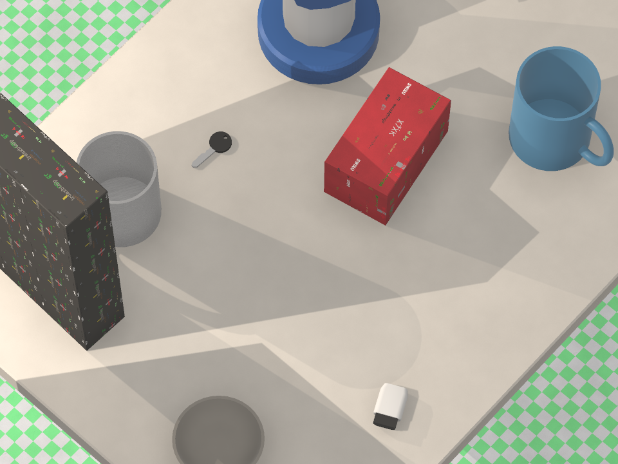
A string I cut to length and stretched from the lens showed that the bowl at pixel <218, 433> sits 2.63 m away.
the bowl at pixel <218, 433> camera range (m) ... 2.63
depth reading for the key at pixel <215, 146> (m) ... 2.76
